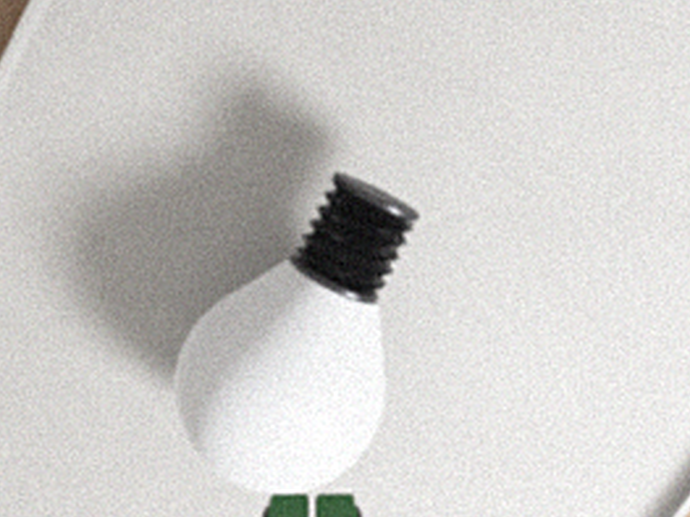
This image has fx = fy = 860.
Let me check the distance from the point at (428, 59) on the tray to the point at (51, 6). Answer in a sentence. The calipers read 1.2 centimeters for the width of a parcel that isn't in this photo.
Going straight from the point at (428, 59) on the tray to the point at (51, 6) covers 11.2 centimeters.
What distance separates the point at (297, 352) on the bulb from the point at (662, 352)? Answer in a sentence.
The direct distance between the point at (297, 352) on the bulb and the point at (662, 352) works out to 12.3 centimeters.
